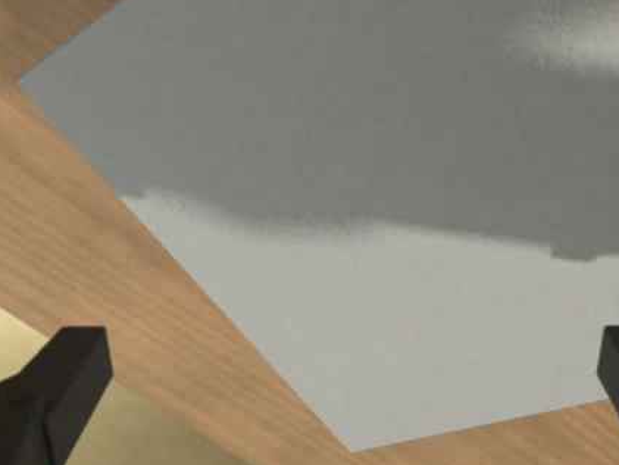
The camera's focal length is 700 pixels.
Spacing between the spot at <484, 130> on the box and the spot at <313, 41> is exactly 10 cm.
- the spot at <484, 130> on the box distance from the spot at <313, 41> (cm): 10
